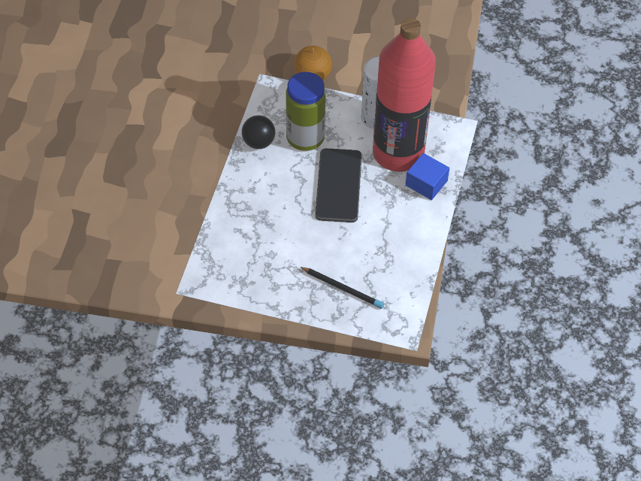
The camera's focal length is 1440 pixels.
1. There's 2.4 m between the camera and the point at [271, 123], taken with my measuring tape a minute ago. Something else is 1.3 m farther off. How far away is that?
3.7 m
